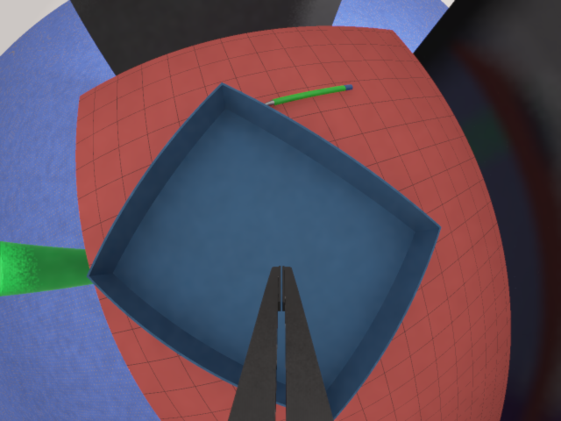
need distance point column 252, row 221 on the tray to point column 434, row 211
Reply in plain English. Close to 22.8 cm.
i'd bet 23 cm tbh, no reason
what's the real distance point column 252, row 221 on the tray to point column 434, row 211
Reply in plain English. Just about 22.8 cm.
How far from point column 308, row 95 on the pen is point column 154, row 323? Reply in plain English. They're about 29 cm apart.
